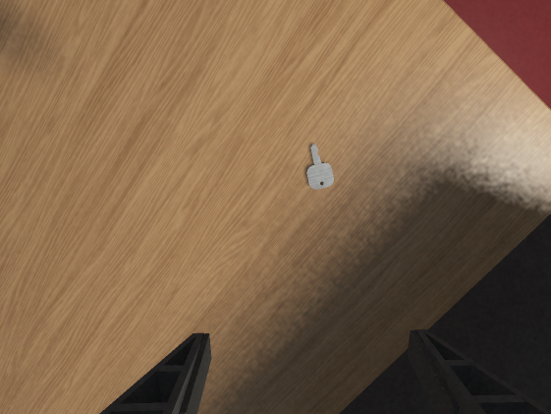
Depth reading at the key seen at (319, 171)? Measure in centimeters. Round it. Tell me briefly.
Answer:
35 cm or so.
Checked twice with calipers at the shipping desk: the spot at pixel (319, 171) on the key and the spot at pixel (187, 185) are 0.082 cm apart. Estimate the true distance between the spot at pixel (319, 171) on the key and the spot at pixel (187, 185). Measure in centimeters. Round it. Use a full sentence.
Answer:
It looks closer to 14 cm, so I'd double-check that 0.082 cm.
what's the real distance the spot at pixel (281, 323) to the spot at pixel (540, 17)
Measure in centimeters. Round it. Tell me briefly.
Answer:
approx 140 cm
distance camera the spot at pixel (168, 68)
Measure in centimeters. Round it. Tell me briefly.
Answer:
The spot at pixel (168, 68) sits about 32 cm away.
